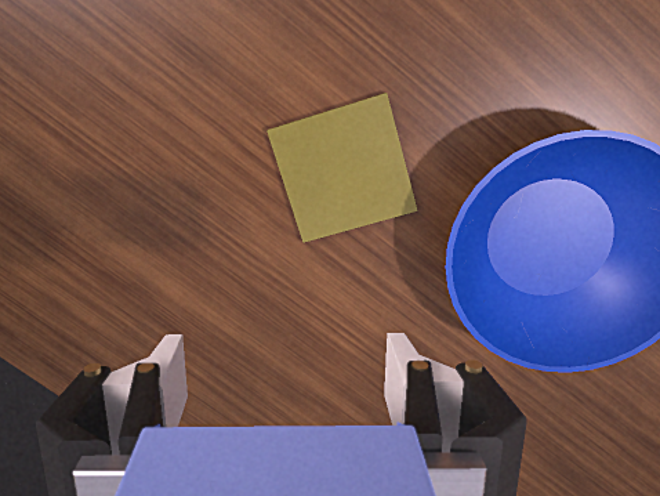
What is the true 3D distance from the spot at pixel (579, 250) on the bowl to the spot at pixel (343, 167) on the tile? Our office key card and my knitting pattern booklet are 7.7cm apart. 13.6cm
